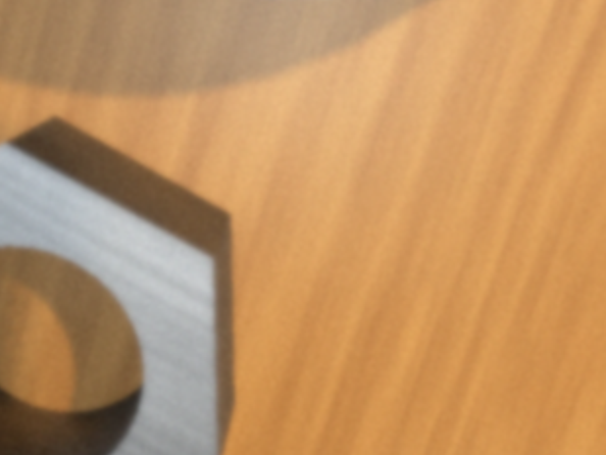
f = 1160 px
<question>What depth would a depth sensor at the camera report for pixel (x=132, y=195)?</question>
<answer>3.8 inches</answer>
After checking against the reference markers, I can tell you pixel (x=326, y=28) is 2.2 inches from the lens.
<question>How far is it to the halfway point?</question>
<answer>1.1 inches</answer>
